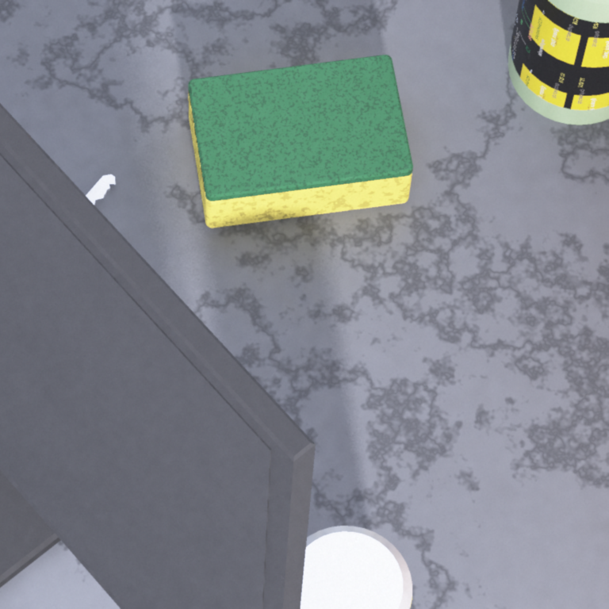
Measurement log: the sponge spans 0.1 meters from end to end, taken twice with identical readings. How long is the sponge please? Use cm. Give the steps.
True size = 10.0 cm (your figure)
Answer: 10.0 cm
